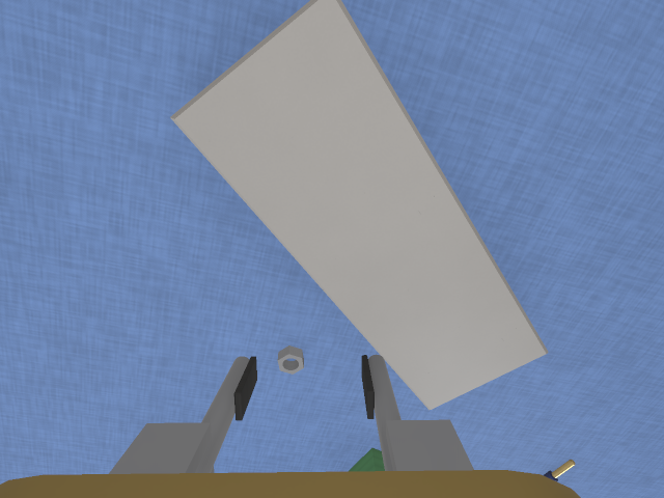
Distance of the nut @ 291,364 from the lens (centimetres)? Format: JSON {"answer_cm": 22.2}
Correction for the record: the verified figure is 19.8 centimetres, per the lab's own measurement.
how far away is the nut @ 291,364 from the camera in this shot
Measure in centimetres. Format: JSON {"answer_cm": 19.8}
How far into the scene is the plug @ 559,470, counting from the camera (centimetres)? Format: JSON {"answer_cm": 24.9}
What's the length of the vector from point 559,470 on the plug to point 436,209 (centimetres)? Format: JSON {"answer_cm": 21.5}
